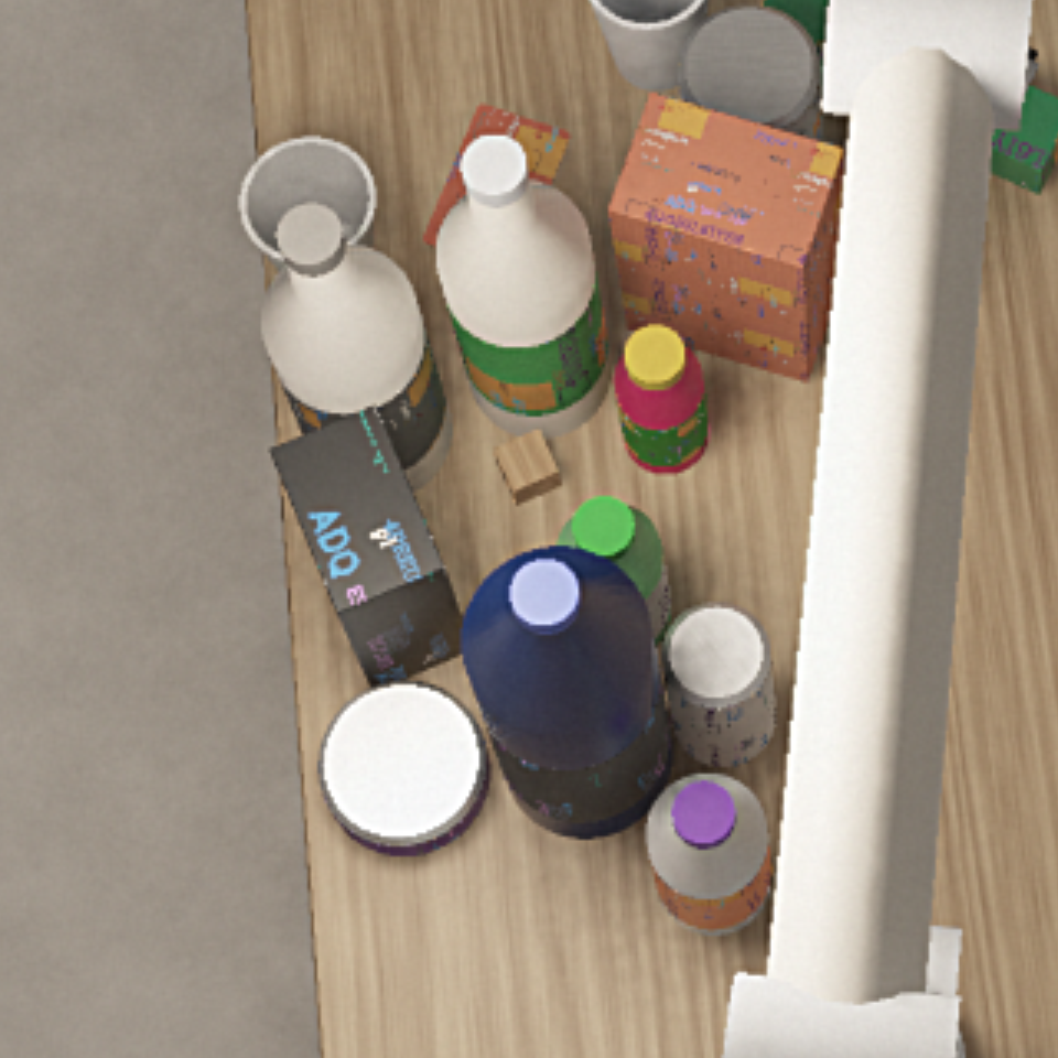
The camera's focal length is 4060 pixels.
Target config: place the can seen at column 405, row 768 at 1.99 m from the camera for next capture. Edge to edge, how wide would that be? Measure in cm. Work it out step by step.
Distance ≈ 204.6 cm
Opposite edges: (319, 768), (487, 768)
Size in pixels = 487 - 319 = 168 px
Physical size = distance * size in pixels / focal length = 204.6 * 168 / 4060 = 8.5 cm
